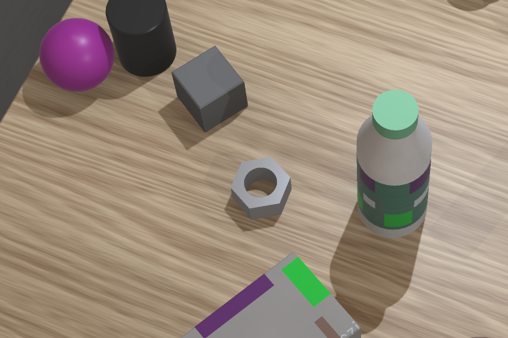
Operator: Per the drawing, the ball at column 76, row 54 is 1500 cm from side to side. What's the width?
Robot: About 5.5 cm, going by the photo. Is 1500 cm a typo?
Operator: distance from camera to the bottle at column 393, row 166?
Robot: 93.1 cm
